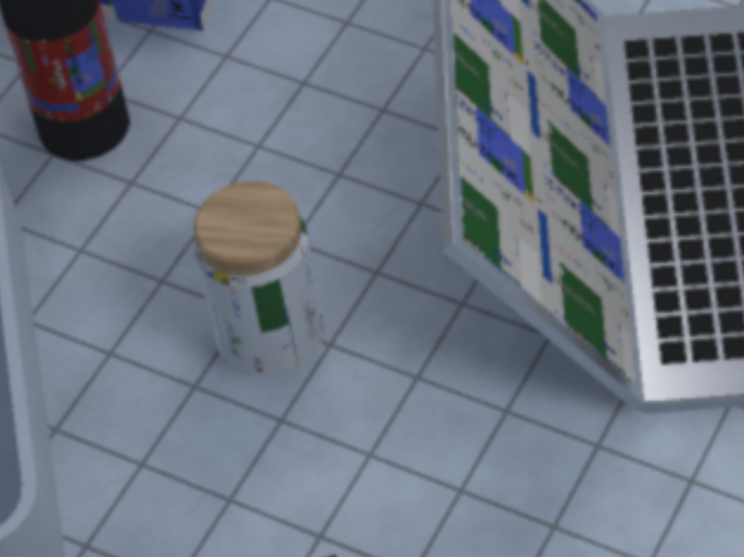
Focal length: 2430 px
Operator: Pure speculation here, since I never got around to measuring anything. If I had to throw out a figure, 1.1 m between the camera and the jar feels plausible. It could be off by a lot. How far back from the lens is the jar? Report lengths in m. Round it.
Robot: 1.4
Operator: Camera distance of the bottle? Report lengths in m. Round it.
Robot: 1.5
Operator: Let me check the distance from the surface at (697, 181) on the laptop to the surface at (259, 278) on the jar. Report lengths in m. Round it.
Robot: 0.3
